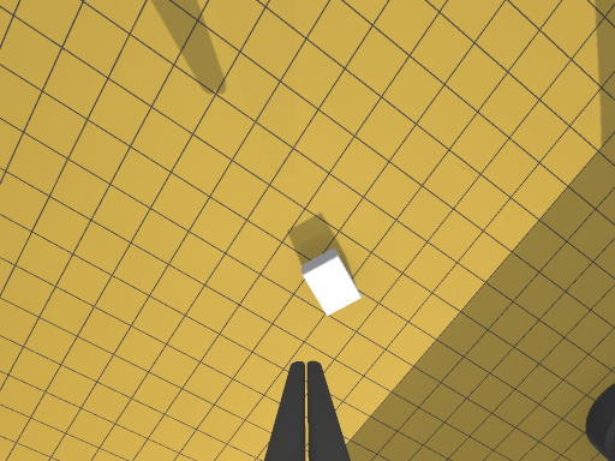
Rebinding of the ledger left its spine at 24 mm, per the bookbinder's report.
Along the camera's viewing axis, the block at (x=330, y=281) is 204 mm out.
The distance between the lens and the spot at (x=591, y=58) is 194 mm.
